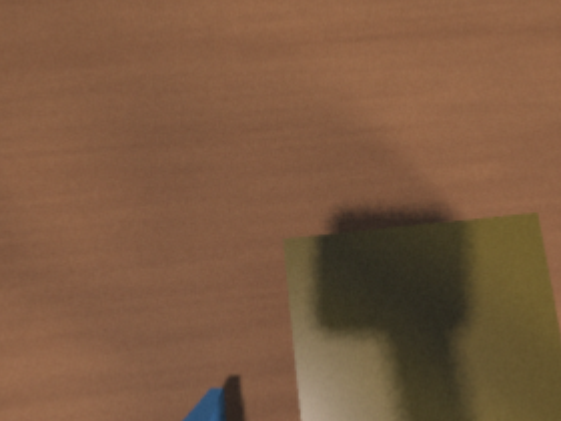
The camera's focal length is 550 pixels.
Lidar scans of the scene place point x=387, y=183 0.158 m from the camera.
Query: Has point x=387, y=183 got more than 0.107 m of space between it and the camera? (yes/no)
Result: yes
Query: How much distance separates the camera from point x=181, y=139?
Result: 0.165 m
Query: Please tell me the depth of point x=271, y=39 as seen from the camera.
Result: 0.173 m
